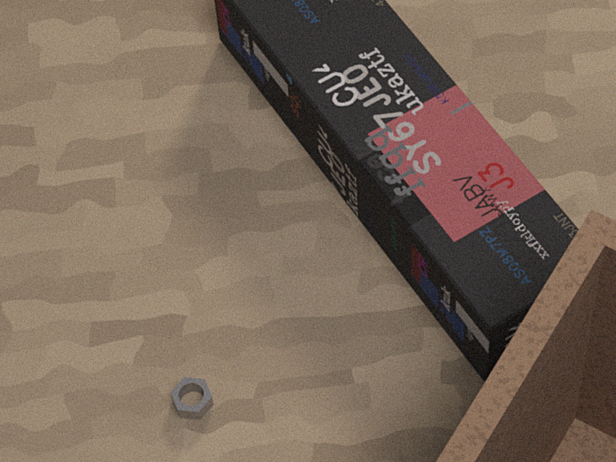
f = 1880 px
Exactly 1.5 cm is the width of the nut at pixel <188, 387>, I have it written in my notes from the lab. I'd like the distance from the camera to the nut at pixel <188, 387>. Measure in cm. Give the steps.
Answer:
Physical span: about 1.5 cm (given)
Endpoints: (174, 405), (210, 391)
Span in pixels = sqrt((210 - 174)^2 + (405 - 391)^2) = 39 px
Depth = focal length * physical span / span in pixels = 1880 * 1.5 / 39 = 72.3 cm
